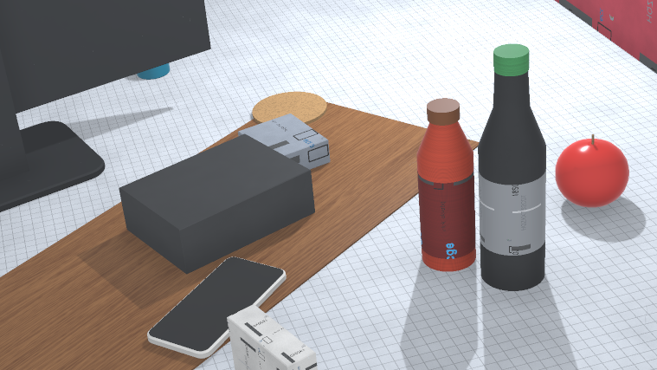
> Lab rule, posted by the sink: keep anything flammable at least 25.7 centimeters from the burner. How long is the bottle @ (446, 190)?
17.2 centimeters.
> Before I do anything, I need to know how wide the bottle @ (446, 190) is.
5.2 centimeters.
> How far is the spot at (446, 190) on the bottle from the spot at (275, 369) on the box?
26.3 centimeters.
